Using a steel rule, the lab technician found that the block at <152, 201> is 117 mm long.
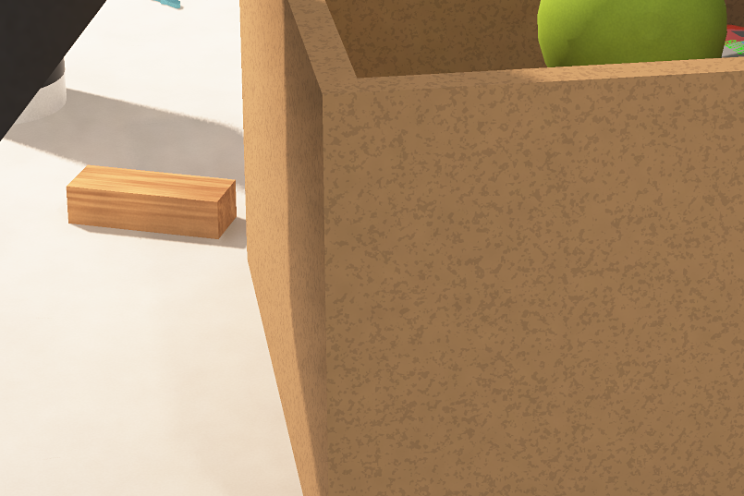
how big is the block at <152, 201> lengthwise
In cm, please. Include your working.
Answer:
Real size = 11.7 cm (from the question)
So the length is 11.7 cm.
